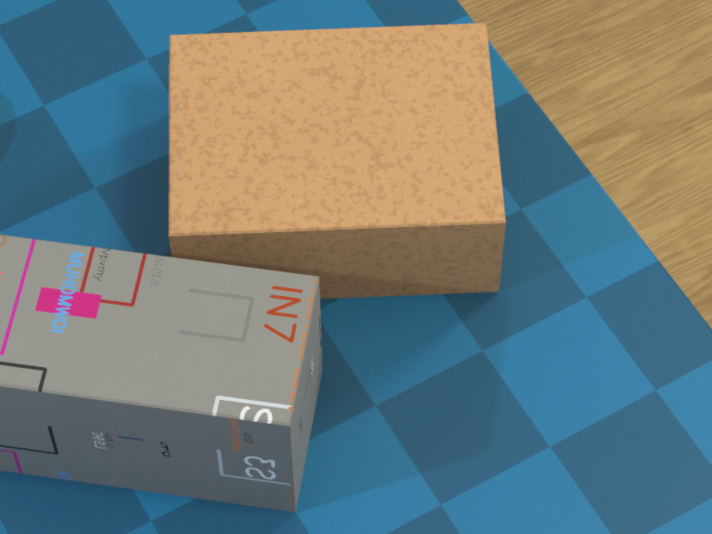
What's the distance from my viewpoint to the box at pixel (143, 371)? 779 mm
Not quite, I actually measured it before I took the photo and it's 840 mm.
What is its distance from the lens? 840 mm
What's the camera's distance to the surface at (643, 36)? 2186 mm
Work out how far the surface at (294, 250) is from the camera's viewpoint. 914 mm
